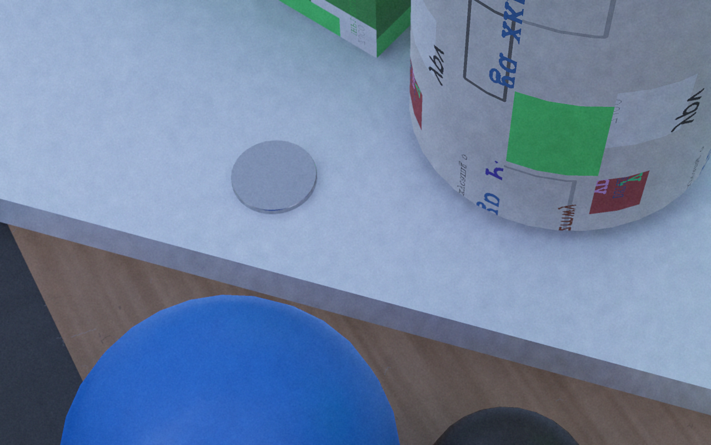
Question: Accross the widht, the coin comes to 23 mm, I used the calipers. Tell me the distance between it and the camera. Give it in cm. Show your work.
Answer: Physical size = 2.3 cm (as stated)
Edge pixels: (231, 177), (316, 177)
Apparent size = 316 - 231 = 85 px
Focal length ≈ 1230 px
Depth = focal length × physical size / apparent size = 1230 × 2.3 / 85 = 33.3 cm
